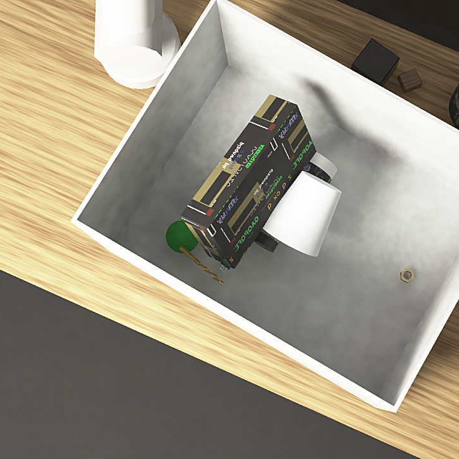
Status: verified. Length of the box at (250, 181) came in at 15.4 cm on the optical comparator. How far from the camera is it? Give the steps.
Physical span = 15.4 cm, as given
Endpoints: (203, 248), (299, 110)
Span in pixels = √((299 − 203)² + (248 − 110)²) = 168 px
Focal length ≈ 930 px
Distance from the camera = focal length × physical span ÷ span in pixels = 930 × 15.4 ÷ 168 = 85.2 cm
